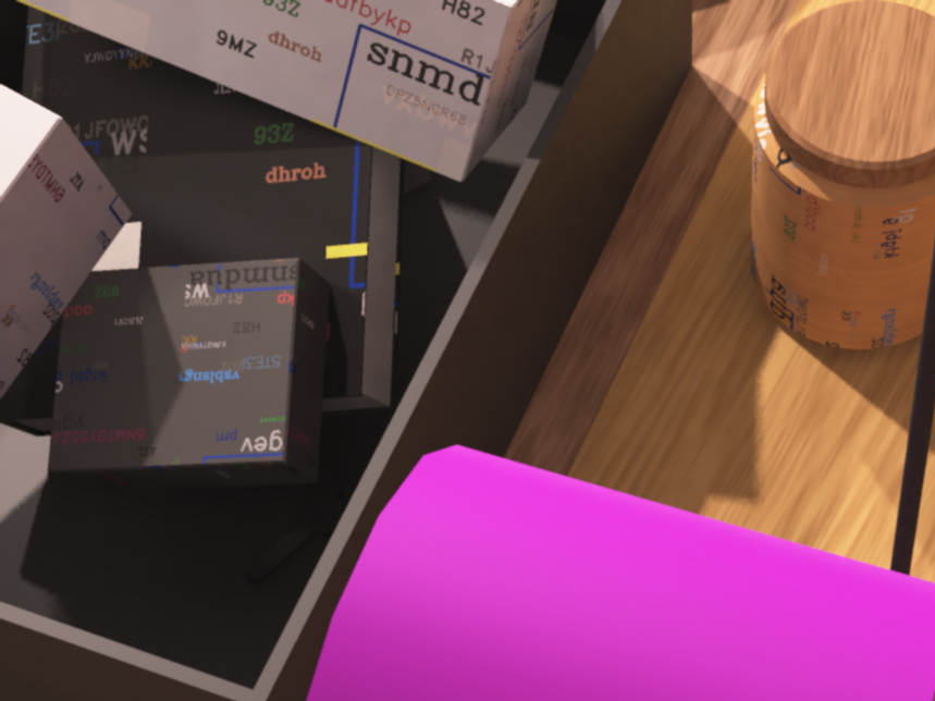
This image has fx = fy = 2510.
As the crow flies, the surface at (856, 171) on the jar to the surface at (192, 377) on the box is 243 millimeters.
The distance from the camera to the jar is 893 millimeters.
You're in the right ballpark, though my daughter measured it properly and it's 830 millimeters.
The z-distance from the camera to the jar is 830 millimeters.
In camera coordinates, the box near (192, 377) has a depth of 804 millimeters.
